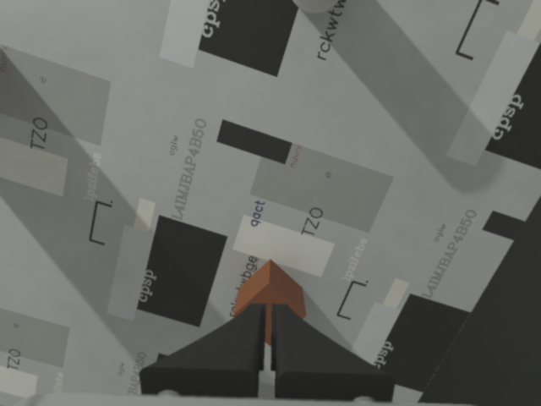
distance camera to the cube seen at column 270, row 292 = 7 inches.
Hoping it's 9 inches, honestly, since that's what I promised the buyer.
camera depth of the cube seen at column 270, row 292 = 7 inches.
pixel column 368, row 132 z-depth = 7 inches.
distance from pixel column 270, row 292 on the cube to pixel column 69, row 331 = 7 inches.
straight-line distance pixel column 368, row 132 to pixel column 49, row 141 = 8 inches.
